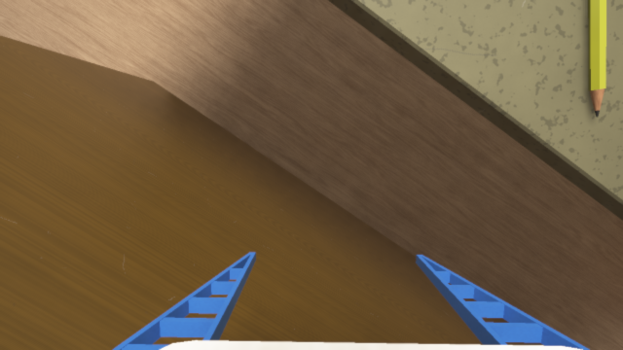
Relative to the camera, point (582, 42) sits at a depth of 21 centimeters.
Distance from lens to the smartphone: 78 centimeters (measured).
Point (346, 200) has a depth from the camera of 95 centimeters.
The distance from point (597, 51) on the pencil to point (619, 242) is 121 centimeters.
